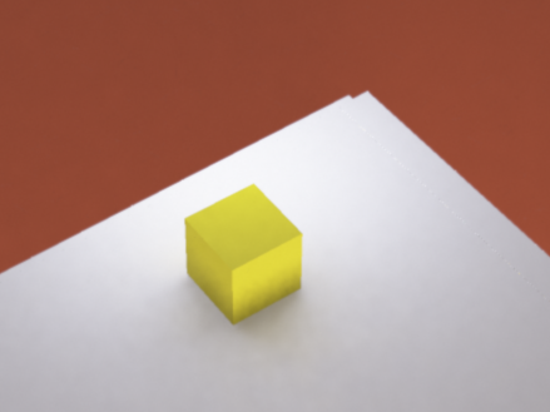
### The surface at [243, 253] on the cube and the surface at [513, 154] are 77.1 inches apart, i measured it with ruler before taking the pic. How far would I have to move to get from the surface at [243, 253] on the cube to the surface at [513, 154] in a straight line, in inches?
77.1 inches.

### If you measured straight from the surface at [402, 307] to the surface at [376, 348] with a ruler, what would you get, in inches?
About 1 inch.

